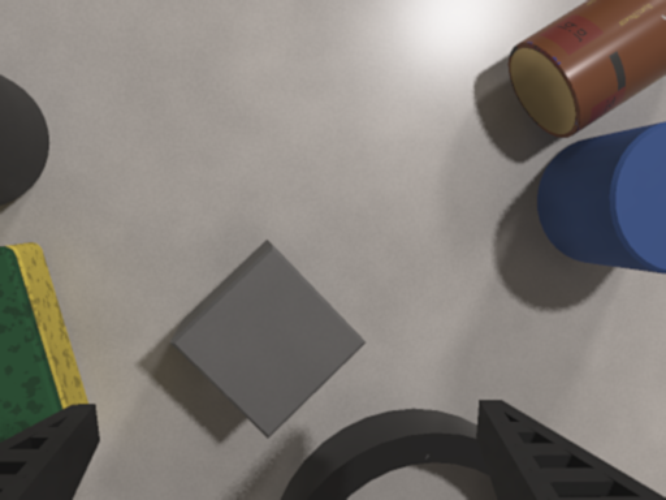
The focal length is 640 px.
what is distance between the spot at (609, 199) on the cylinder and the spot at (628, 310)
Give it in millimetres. About 68 millimeters
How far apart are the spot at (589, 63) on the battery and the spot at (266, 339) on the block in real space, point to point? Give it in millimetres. About 120 millimeters
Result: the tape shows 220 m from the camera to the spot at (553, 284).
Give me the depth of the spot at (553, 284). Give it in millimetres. I think there's been a mix-up: it looks like 219 millimeters, not 220 m.
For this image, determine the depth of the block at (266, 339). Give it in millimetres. About 168 millimeters
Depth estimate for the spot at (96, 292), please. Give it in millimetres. About 197 millimeters
